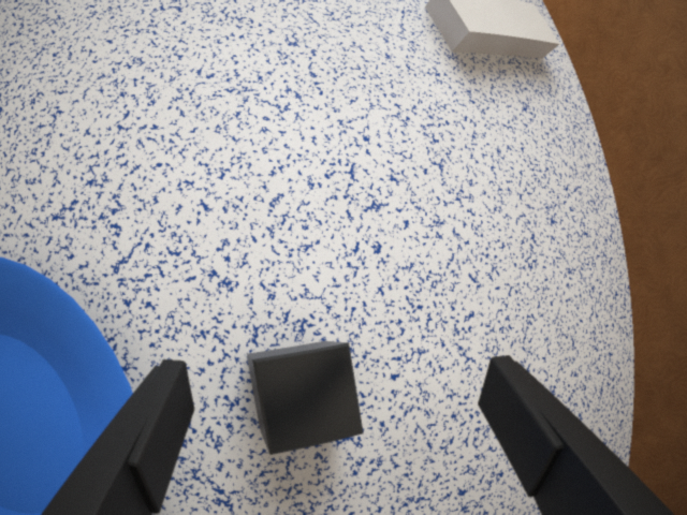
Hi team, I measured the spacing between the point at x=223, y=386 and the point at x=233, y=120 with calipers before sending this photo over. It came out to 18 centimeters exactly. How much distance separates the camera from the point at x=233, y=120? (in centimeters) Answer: 25 centimeters
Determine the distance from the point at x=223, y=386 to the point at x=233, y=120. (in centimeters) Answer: 18 centimeters
